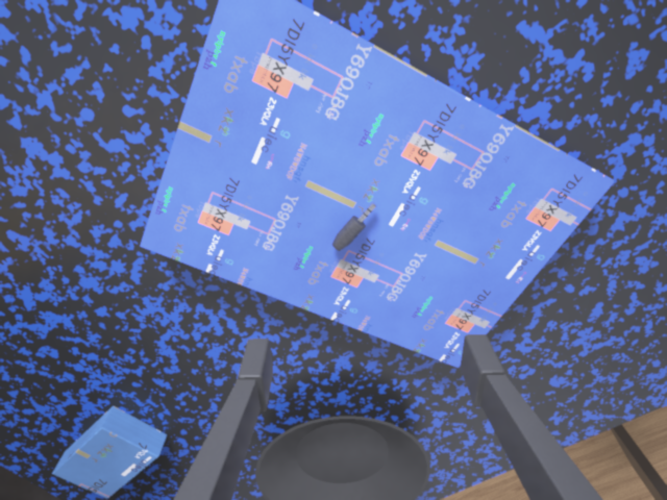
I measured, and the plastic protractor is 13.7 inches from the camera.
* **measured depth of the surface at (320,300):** 11.3 inches
